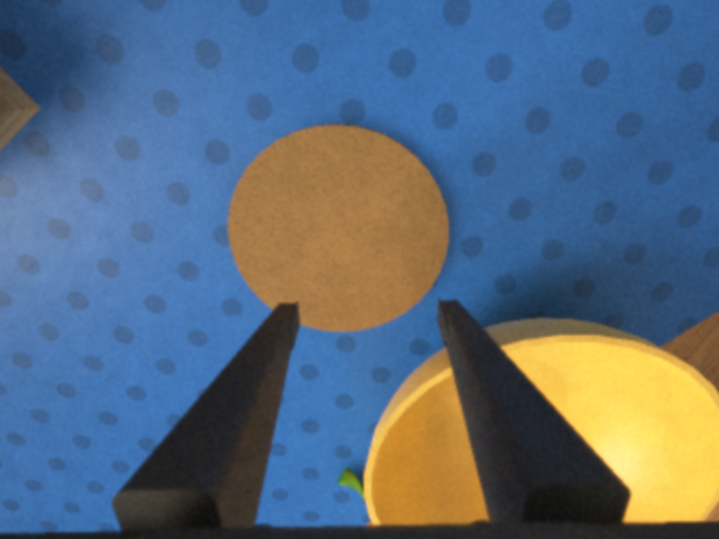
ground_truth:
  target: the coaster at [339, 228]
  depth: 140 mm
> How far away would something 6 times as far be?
That would be 840 mm.
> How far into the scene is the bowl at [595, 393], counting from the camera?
It's 164 mm away.
